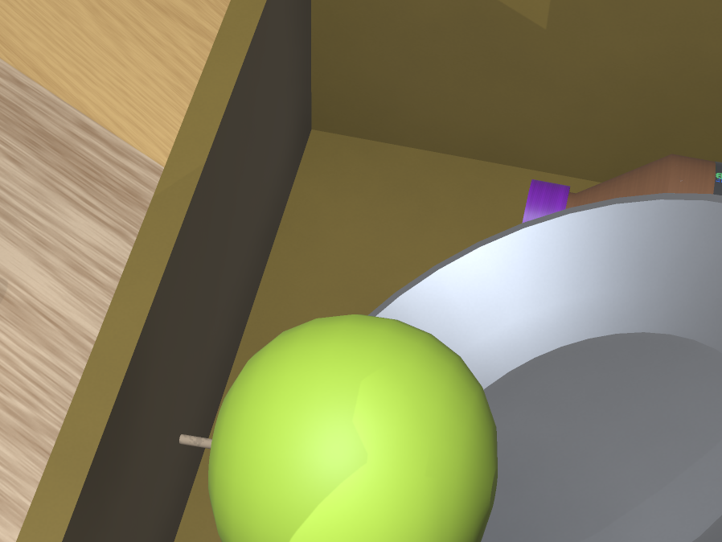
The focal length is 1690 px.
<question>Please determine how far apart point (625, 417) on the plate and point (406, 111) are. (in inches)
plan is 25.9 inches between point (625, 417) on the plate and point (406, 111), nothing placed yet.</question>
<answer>Around 7.7 inches.</answer>
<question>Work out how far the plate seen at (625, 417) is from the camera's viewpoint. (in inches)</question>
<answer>Around 18.2 inches.</answer>
